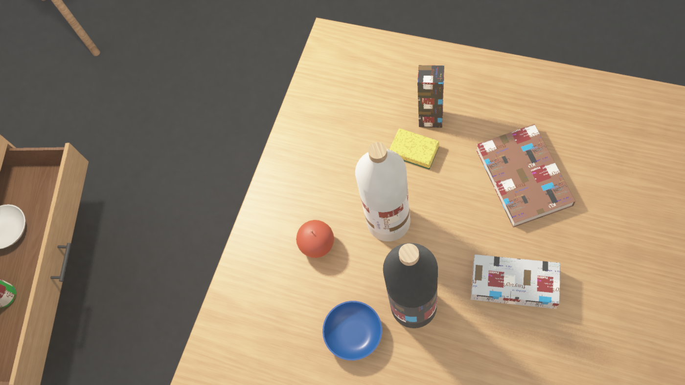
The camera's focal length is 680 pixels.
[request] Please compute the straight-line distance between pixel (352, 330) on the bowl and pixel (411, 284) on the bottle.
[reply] 0.277m.
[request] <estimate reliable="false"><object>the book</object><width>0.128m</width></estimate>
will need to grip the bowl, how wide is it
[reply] 0.111m.
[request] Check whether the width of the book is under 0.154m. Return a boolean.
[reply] True
